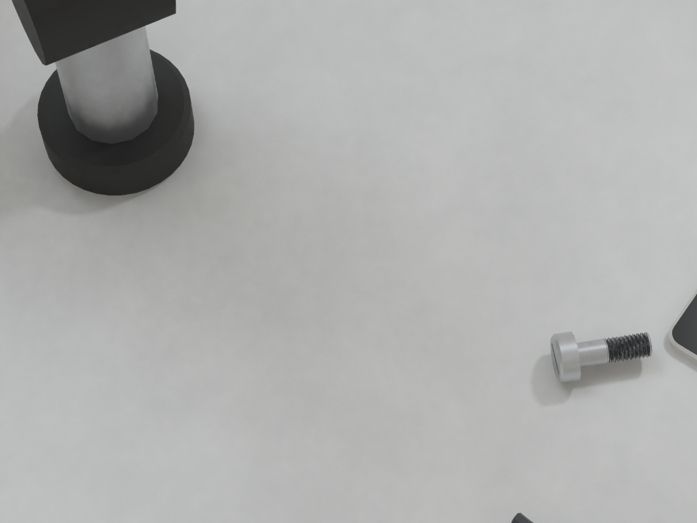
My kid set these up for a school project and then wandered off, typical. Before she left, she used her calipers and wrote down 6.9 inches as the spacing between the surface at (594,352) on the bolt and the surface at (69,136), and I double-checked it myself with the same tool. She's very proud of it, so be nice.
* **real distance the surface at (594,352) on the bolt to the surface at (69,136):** 6.9 inches
